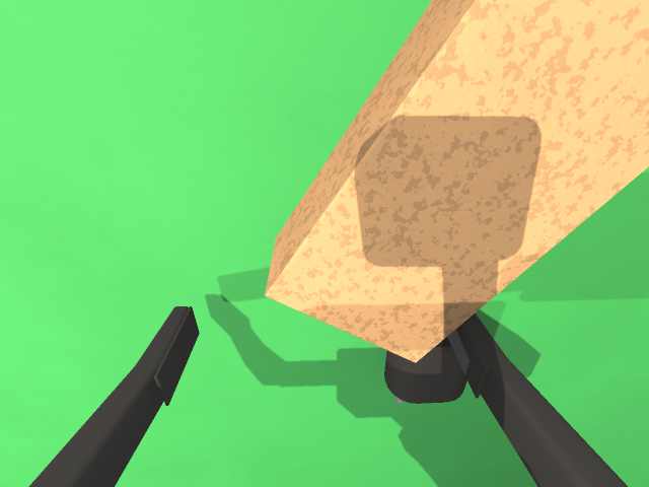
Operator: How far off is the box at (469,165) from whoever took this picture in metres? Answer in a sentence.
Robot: That's 0.073 m.
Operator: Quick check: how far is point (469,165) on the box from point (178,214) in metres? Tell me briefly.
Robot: Roughly 0.095 m.
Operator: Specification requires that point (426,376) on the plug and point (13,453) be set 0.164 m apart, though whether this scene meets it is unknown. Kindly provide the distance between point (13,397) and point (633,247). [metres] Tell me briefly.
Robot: Close to 0.3 m.
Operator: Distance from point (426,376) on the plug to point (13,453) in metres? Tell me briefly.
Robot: Close to 0.253 m.
